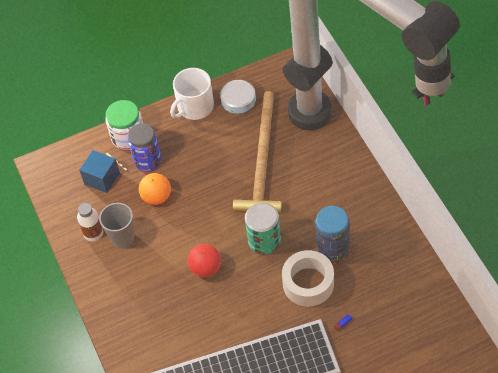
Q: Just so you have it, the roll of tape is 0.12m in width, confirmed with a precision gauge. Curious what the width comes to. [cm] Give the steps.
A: Actual size ~ 12.0 cm (from the question)
There's nothing to calculate: the width is 12.0 cm.
